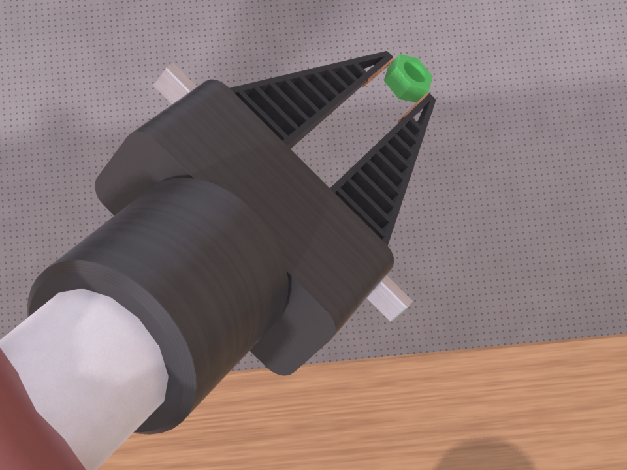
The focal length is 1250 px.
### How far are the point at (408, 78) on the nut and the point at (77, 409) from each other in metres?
~0.273 m

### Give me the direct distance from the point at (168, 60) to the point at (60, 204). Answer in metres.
~0.254 m

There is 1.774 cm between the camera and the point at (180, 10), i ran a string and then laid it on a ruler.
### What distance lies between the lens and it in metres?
About 1.774 m, going by the photo. Is 1.774 cm a typo?

